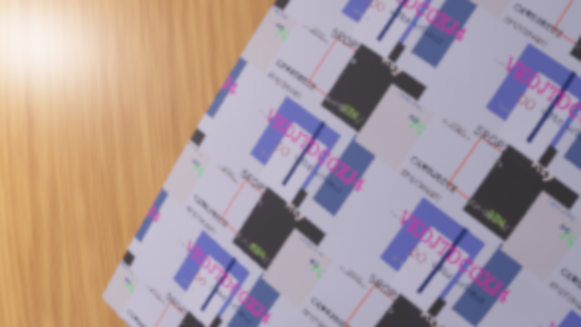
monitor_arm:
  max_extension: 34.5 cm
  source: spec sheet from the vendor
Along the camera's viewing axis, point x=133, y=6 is 30.8 cm out.
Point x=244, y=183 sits 27.5 cm from the camera.
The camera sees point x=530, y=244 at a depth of 22.1 cm.
